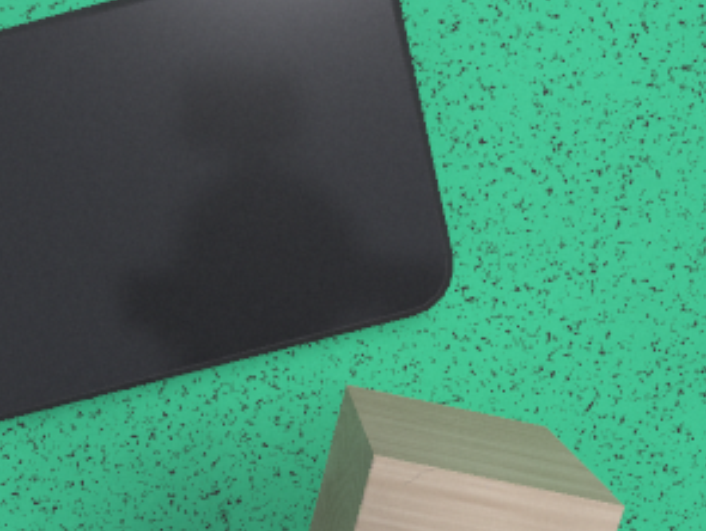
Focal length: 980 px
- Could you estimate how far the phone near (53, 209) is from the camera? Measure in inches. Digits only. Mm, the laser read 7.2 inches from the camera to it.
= 7.2
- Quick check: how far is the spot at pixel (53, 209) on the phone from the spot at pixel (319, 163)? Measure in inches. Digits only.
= 2
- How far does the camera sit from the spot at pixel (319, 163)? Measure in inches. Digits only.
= 7.4
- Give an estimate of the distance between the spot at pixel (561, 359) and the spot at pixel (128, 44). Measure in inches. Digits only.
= 4.2
